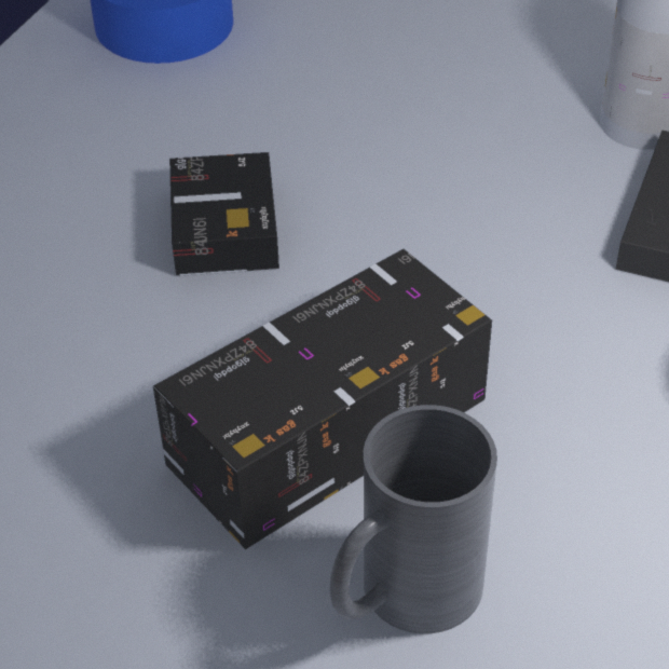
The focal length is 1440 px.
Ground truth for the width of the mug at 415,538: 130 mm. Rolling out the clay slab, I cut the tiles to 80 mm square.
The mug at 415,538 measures 130 mm across.
